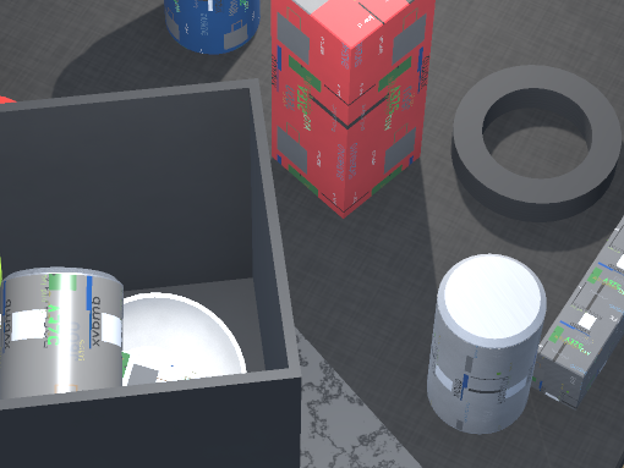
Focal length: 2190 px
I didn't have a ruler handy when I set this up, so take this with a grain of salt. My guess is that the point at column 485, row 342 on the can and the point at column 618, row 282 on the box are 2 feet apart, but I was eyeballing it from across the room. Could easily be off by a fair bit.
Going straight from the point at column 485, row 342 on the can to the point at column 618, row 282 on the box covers 0.5 feet.
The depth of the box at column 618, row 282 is 4.6 feet.
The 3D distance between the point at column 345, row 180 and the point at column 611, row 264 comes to 0.6 feet.
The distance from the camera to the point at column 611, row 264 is 4.7 feet.
